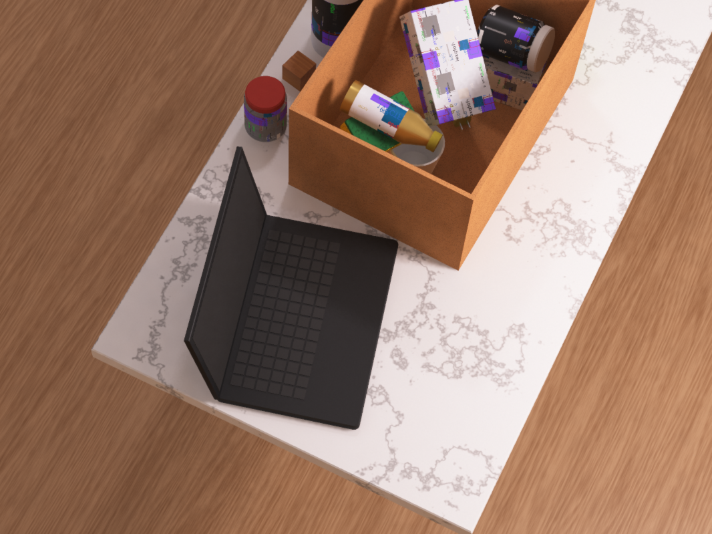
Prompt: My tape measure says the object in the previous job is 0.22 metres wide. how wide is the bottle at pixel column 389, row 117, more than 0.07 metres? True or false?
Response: false

